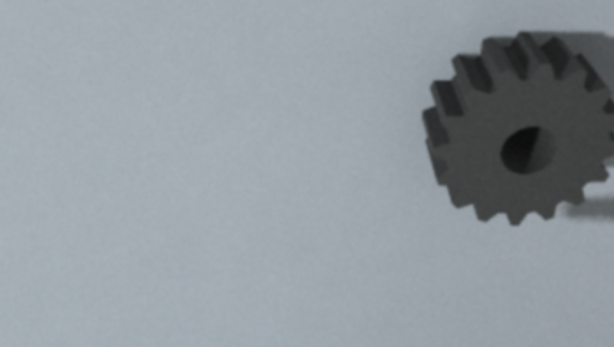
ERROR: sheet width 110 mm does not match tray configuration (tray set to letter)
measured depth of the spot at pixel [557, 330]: 186 mm
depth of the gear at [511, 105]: 127 mm
